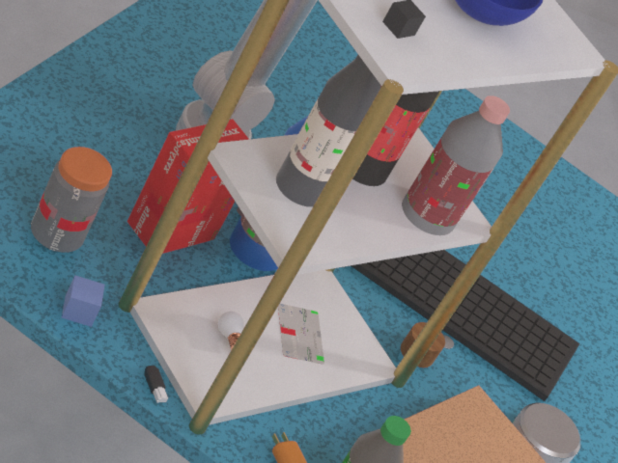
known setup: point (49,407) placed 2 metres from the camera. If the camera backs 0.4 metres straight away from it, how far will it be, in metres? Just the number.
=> 2.4
